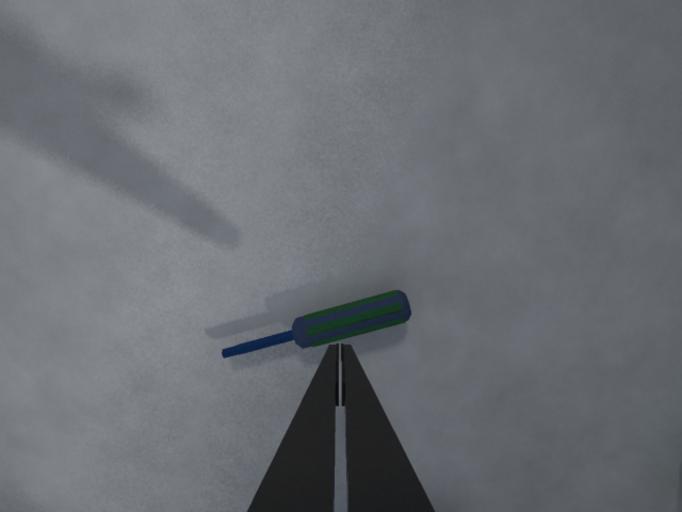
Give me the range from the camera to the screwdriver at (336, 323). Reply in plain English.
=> The screwdriver at (336, 323) has a depth from the camera of 17.3 centimeters.
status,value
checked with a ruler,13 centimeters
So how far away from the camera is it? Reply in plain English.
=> In camera coordinates, the screwdriver at (336, 323) has a depth of 13 centimeters.
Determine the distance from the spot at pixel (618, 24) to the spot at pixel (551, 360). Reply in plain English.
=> A string stretched from the spot at pixel (618, 24) to the spot at pixel (551, 360) would measure 15.1 centimeters.
